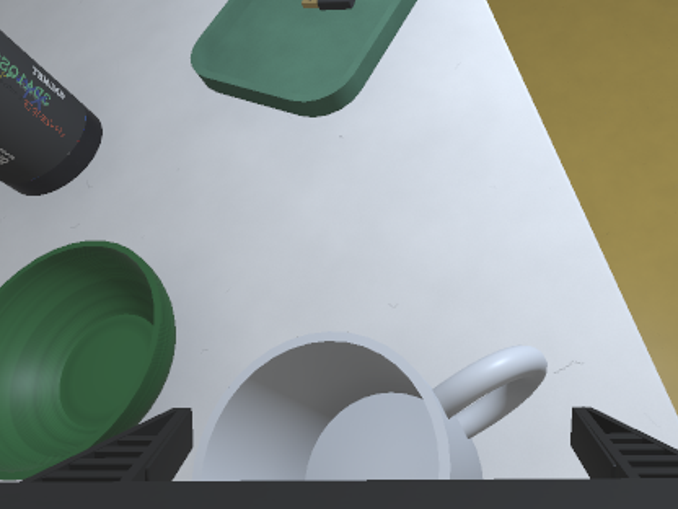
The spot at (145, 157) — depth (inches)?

Approximately 14.1 in

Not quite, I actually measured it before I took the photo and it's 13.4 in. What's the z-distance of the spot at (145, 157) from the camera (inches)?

13.4 in

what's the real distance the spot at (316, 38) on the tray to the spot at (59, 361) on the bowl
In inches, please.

Approximately 8.8 in

